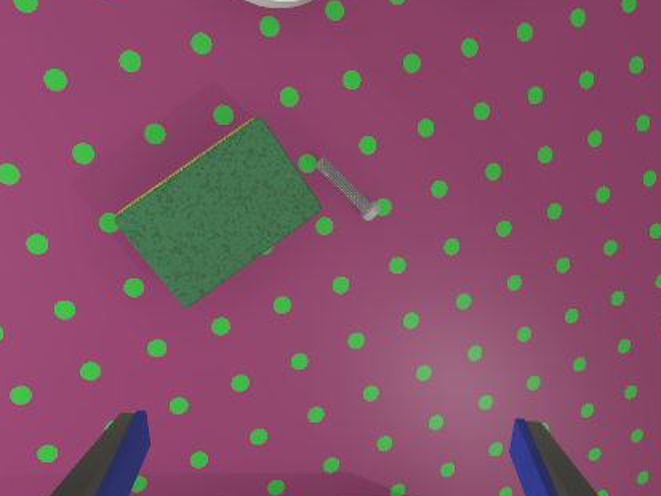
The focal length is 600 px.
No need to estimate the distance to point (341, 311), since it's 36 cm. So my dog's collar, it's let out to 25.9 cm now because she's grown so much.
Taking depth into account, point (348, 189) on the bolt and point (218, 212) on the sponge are 7.7 cm apart.
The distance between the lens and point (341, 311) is 36 cm.
